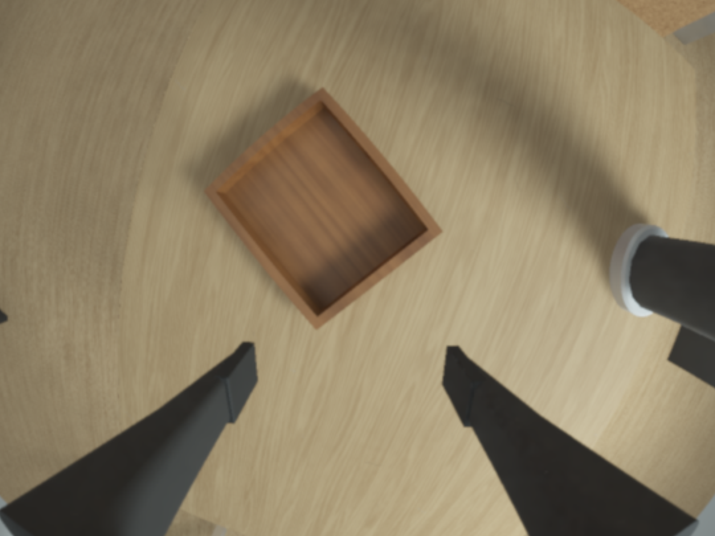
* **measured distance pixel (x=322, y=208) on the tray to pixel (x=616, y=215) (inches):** 10.6
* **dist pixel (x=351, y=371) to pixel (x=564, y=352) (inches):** 7.9
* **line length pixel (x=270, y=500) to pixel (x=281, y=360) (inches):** 7.4
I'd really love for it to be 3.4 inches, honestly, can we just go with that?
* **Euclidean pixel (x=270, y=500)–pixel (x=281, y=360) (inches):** 7.4
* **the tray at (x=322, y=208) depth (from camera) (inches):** 9.5
